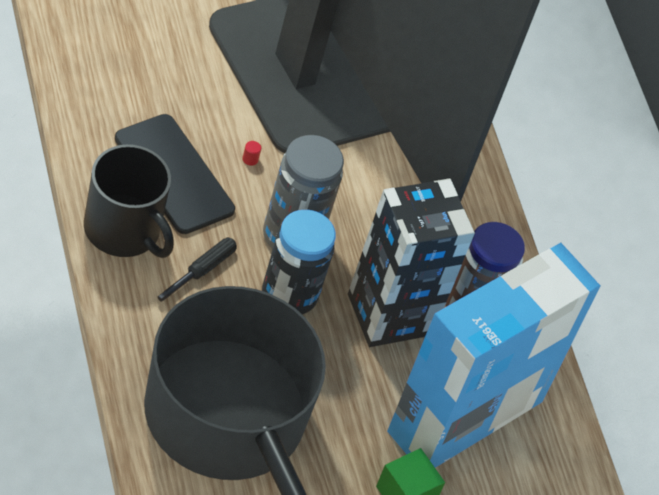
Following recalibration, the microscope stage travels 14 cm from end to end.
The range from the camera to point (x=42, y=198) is 339 cm.
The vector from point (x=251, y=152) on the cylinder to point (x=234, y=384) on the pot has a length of 29 cm.
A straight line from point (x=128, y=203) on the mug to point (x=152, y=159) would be 8 cm long.
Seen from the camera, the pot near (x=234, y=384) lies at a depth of 221 cm.
